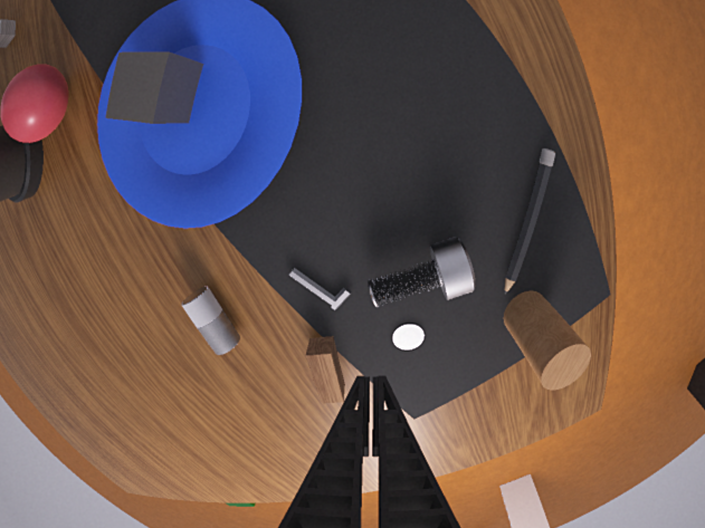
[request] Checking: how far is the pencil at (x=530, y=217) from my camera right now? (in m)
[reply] 0.19
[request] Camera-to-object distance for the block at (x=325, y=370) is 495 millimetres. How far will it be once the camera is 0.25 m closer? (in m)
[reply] 0.245
